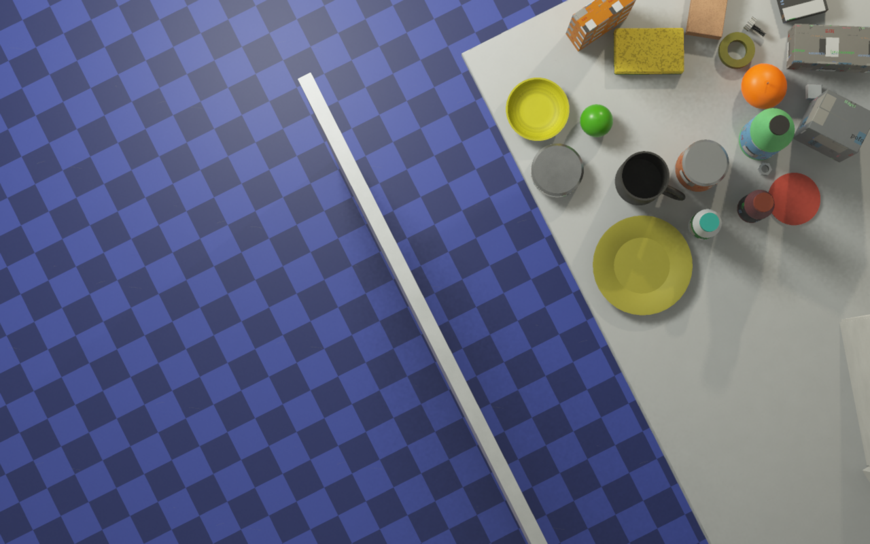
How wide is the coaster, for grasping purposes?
7 cm
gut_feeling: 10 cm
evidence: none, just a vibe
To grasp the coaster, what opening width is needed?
7 cm
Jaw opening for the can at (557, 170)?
9 cm
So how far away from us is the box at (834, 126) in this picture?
337 cm
